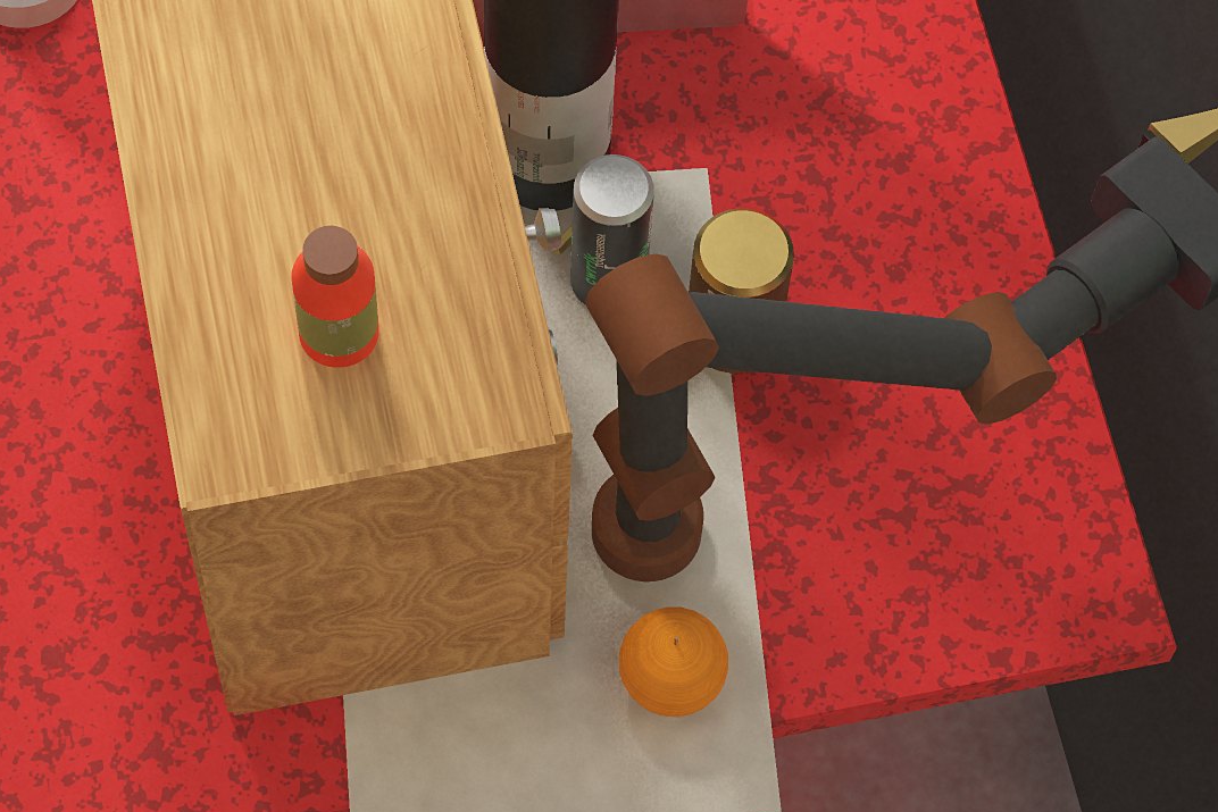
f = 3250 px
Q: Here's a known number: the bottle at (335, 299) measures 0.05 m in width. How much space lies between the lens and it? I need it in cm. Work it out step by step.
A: Actual span = 5.0 cm (given)
Opposite edges: (295, 301), (375, 292)
Span in the image = √((375 − 295)² + (301 − 292)²) = 81 px
Distance = focal length × actual span / span in the image = 3250 × 5.0 / 81 = 200.6 cm
